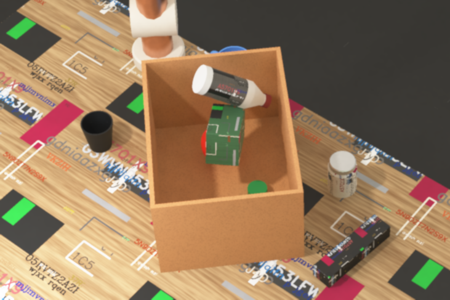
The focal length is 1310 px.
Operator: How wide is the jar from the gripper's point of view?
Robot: Looks like 0.06 metres.
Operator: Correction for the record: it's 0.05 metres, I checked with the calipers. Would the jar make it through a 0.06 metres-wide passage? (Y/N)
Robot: Y
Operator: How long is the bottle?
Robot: It's 0.14 metres long.
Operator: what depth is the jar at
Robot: The camera is 2.26 metres from the jar.
